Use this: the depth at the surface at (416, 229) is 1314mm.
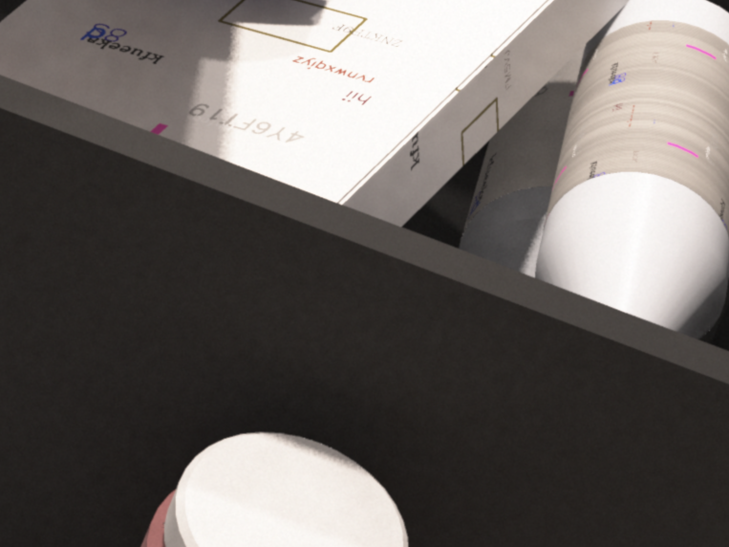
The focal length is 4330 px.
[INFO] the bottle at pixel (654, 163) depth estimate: 1176mm
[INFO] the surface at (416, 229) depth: 1314mm
